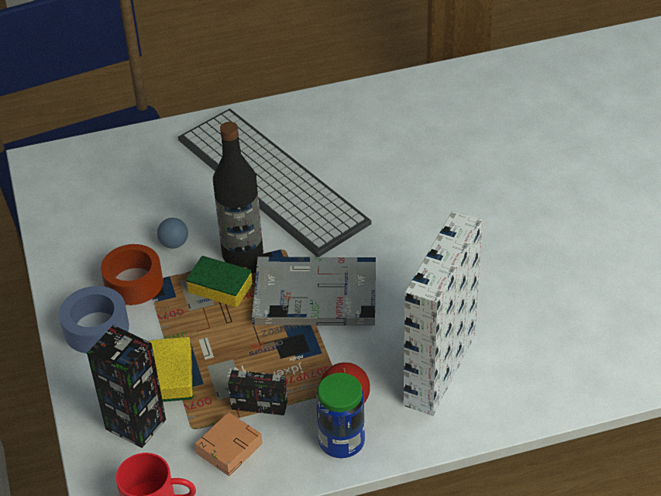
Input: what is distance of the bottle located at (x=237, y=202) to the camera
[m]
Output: 2.37m
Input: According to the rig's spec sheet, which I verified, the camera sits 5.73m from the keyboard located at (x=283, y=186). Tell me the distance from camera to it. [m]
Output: 5.73m
